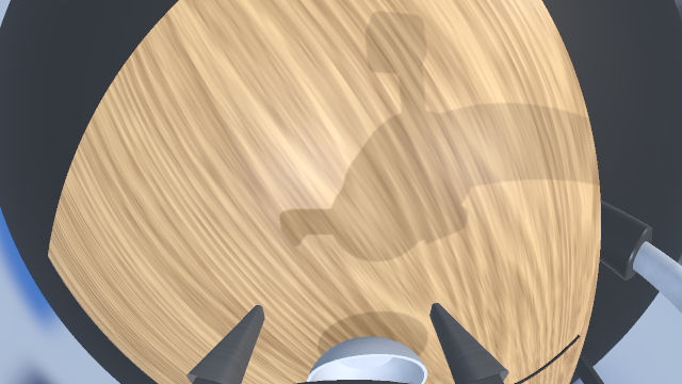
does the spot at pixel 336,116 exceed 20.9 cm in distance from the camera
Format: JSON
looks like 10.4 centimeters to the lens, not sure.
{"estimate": false}

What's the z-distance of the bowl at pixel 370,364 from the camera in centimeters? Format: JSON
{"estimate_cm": 20.5}

